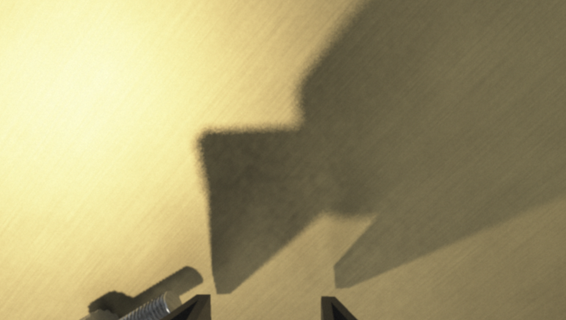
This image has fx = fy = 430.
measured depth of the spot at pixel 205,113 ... 0.11 meters.
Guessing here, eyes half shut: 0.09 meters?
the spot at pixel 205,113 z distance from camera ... 0.11 meters.
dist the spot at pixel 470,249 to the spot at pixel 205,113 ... 0.09 meters.
